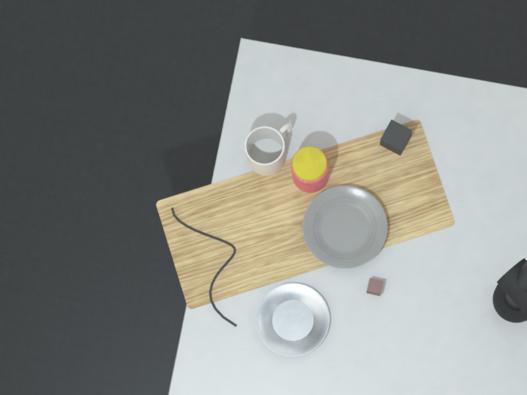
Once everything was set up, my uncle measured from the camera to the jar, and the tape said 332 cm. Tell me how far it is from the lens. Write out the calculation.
Depth ≈ 332.0 cm (as stated)
No estimate is needed, so the answer is 332.0 cm.
